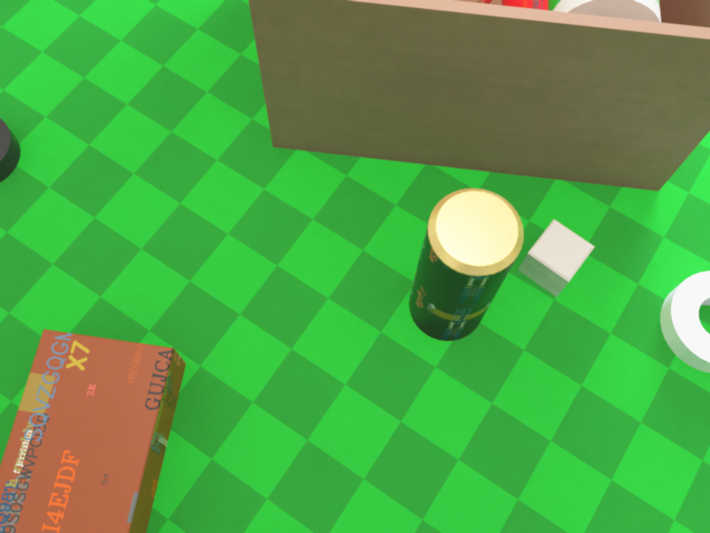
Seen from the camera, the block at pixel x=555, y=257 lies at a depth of 507 millimetres.
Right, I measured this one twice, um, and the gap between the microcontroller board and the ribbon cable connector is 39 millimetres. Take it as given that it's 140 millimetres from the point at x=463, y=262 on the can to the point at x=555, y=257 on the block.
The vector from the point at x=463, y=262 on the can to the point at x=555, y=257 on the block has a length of 140 millimetres.
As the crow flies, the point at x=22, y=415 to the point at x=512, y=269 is 351 millimetres.
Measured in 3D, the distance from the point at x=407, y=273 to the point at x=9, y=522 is 307 millimetres.
